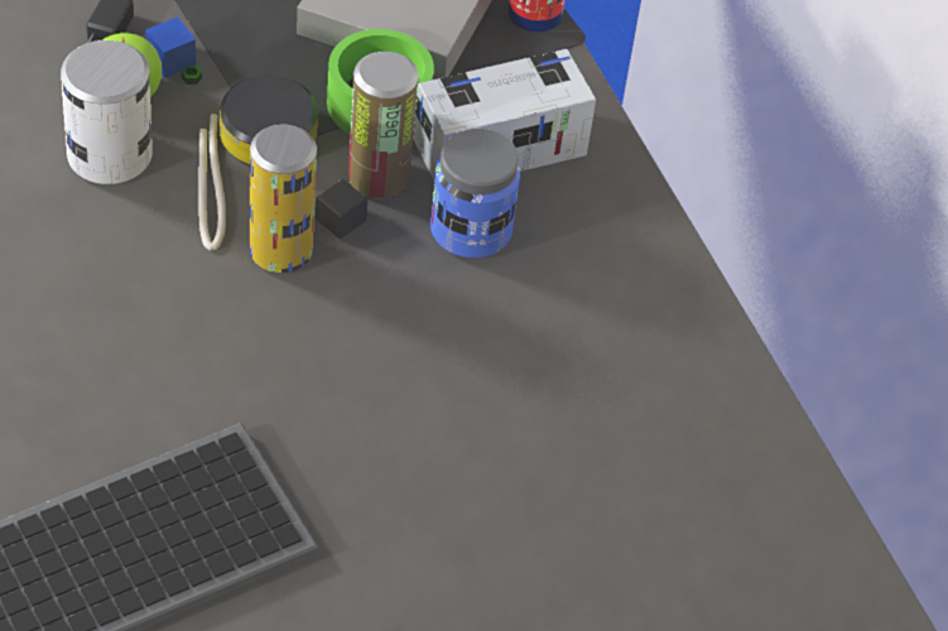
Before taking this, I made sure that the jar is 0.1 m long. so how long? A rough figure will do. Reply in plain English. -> It's 0.1 m long.
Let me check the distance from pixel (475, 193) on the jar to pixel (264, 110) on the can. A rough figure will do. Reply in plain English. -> I get 0.2 m.
